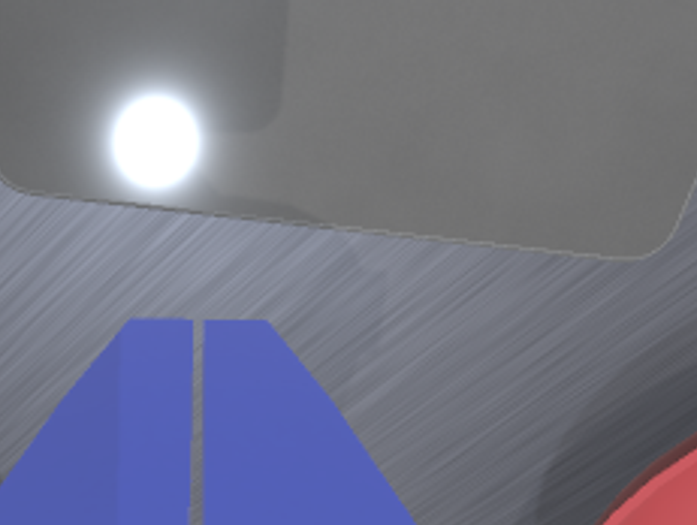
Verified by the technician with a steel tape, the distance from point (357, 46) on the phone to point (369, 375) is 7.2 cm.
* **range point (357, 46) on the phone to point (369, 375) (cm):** 7.2
